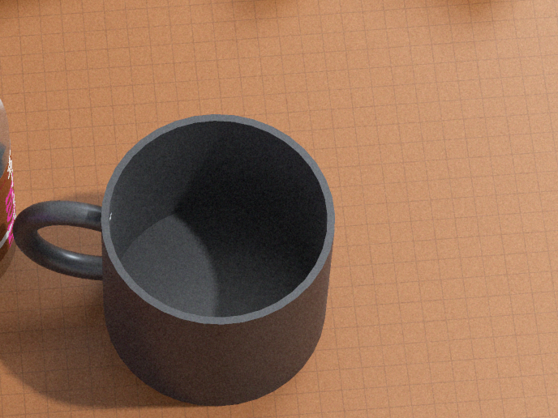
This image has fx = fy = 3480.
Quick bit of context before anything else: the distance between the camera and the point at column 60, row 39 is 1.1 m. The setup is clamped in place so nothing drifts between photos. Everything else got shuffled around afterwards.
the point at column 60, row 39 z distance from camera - 1.1 m.
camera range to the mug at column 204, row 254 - 1.1 m.
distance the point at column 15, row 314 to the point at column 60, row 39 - 0.1 m.
